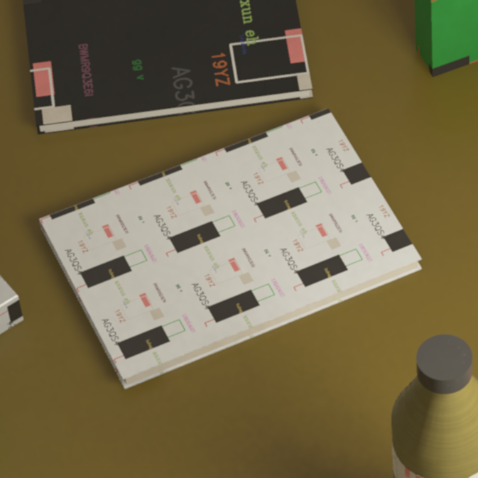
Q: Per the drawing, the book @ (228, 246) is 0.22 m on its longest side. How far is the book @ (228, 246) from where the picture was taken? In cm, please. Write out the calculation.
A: Actual size = 22.0 cm (given)
Endpoints: (80, 304), (375, 185)
Size in the image = sqrt((375 - 80)^2 + (304 - 185)^2) = 318 px
Focal length ≈ 2780 px
Distance = focal length * actual size / size in the image = 2780 * 22.0 / 318 = 192.3 cm
